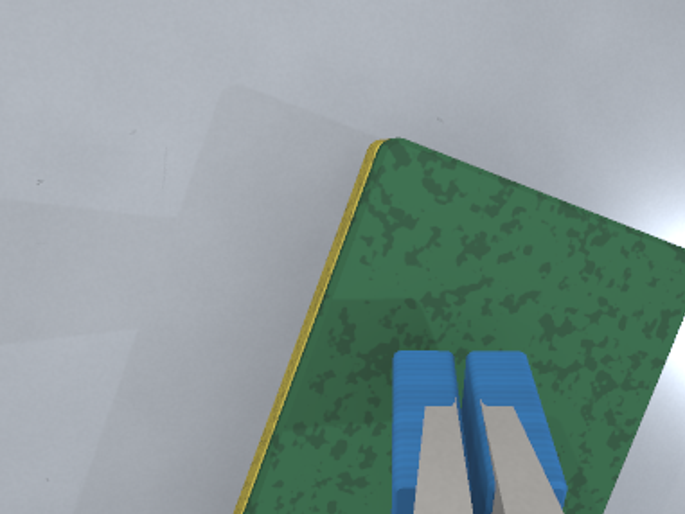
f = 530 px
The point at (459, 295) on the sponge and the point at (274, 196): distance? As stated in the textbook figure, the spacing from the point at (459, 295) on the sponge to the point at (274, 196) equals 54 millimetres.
54 millimetres
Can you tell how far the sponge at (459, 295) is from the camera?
Roughly 110 millimetres
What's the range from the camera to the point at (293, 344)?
Roughly 144 millimetres
